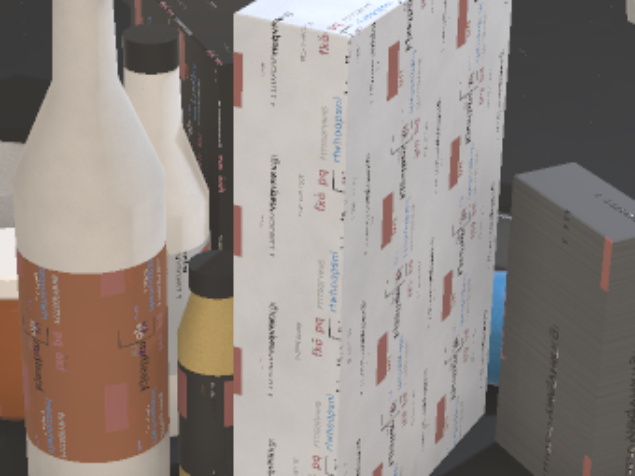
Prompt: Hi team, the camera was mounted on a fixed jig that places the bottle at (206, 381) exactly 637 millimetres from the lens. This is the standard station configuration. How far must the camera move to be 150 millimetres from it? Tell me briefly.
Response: That would be 487 millimetres.

